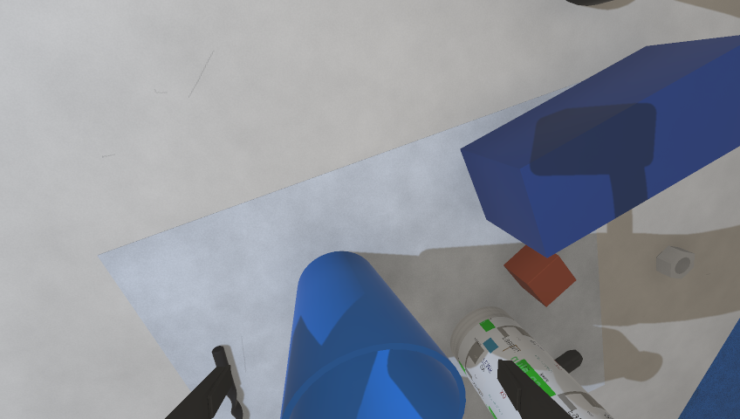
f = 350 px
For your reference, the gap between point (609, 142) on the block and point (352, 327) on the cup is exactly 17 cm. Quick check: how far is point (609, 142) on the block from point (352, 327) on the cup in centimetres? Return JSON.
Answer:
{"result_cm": 17}
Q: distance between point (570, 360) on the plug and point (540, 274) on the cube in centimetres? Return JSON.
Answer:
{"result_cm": 13.2}
